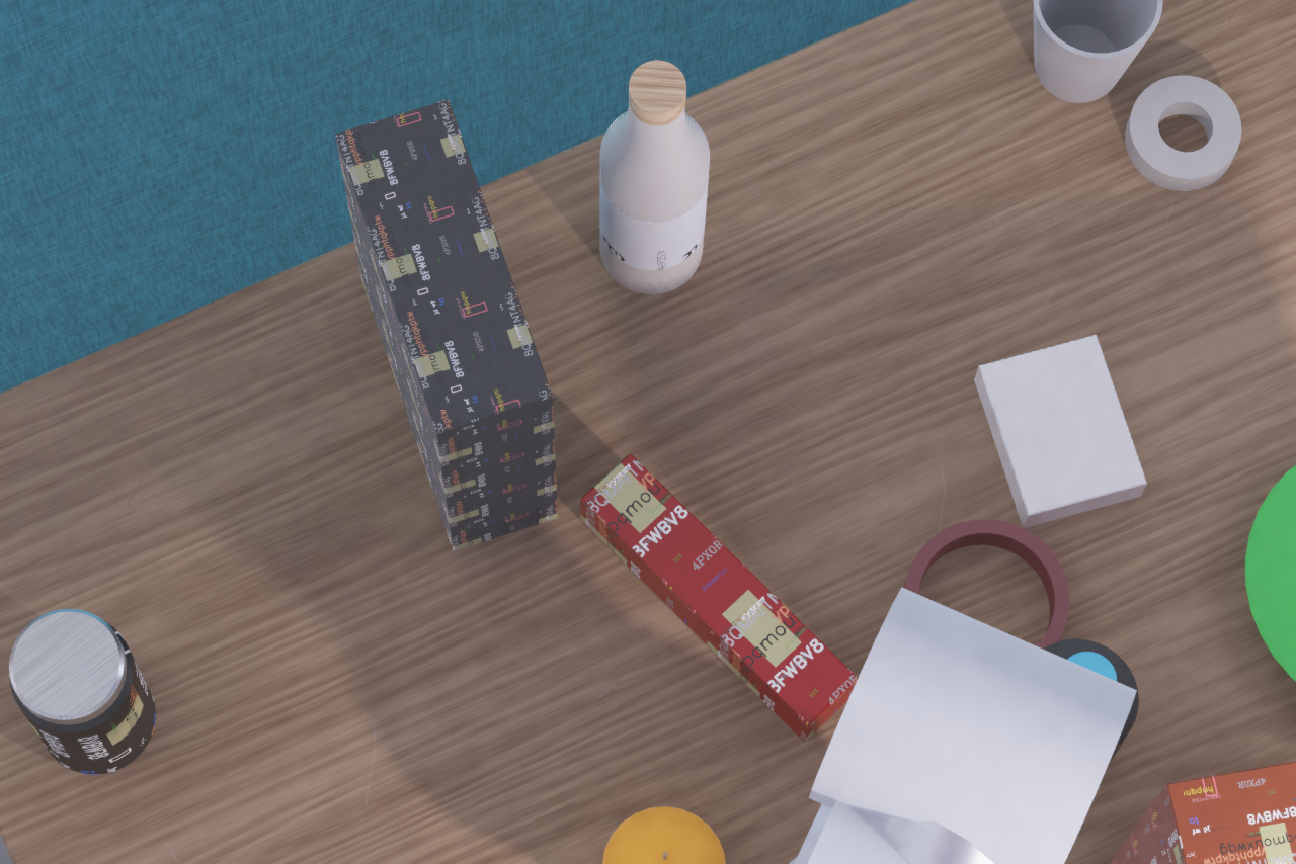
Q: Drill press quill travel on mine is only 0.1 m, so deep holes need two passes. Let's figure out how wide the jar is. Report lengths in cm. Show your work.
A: Distance from the camera ≈ 186.2 cm
Edges: (32, 724), (133, 657)
Size in the image = √((133 − 32)² + (724 − 657)²) = 121 px
Focal length ≈ 3540 px
Physical size = distance from the camera × size in the image ÷ focal length = 186.2 × 121 ÷ 3540 = 6.4 cm
